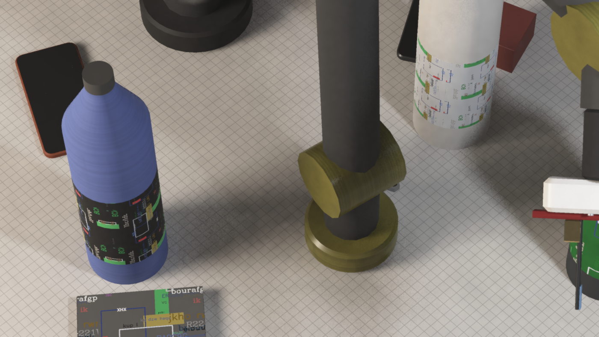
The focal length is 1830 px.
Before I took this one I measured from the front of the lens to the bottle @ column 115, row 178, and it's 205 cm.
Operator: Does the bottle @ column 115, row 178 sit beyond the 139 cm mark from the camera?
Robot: yep
